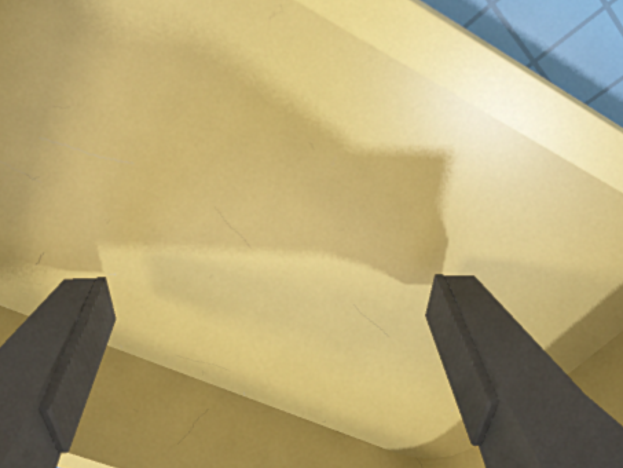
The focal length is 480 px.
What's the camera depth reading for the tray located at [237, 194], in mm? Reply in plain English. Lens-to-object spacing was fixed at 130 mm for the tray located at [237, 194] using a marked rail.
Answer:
The distance between the lens and the tray located at [237, 194] is 130 millimeters.
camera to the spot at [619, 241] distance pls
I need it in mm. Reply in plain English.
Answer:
The depth of the spot at [619, 241] is 141 millimeters.
